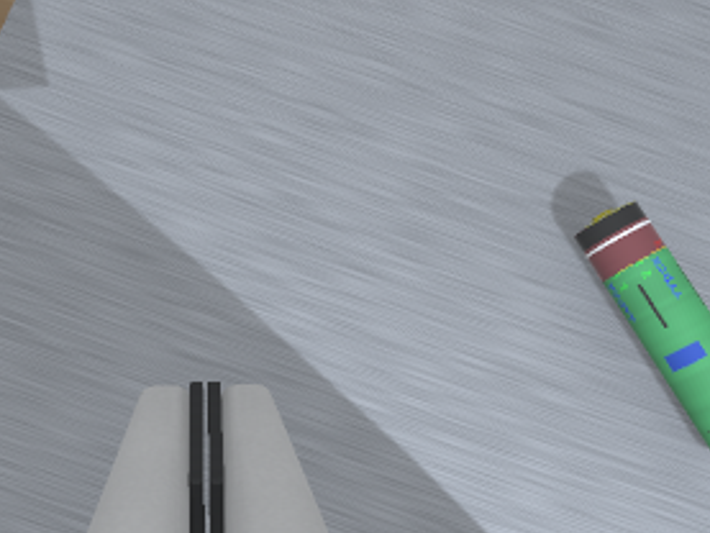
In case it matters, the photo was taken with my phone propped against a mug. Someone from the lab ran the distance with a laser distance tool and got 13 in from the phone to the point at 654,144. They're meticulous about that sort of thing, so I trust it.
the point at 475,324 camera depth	12 in
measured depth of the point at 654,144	13 in
